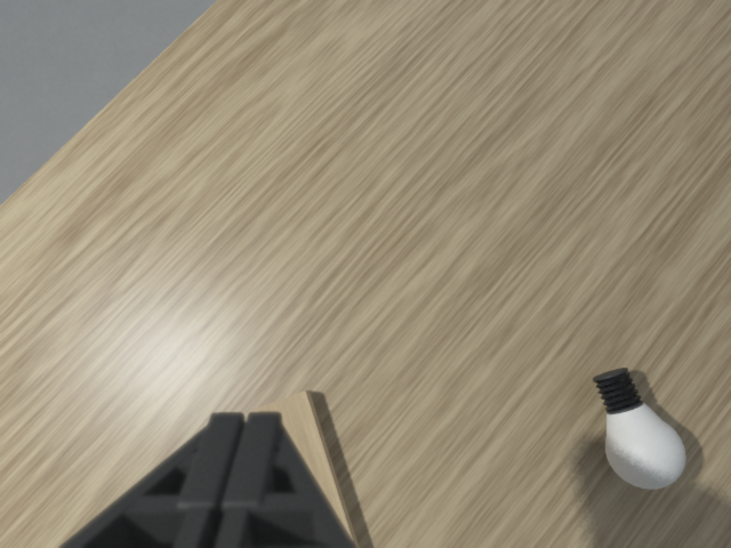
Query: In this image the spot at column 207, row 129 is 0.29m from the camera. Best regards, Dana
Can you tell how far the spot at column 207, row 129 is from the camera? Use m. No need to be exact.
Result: 0.29m
